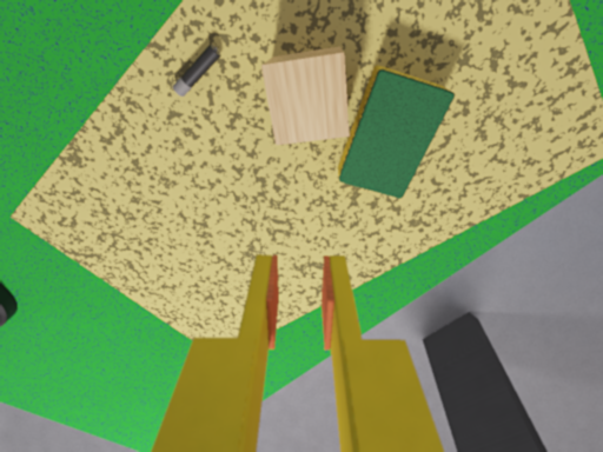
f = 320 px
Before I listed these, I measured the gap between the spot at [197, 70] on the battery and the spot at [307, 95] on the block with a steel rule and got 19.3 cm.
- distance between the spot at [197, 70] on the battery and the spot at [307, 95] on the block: 19.3 cm.
